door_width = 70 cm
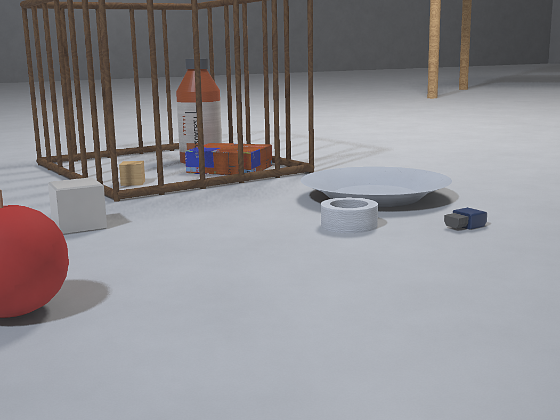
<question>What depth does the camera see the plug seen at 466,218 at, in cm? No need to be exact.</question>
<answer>roughly 55 cm</answer>
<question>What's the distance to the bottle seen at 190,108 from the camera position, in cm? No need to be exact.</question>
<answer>roughly 88 cm</answer>
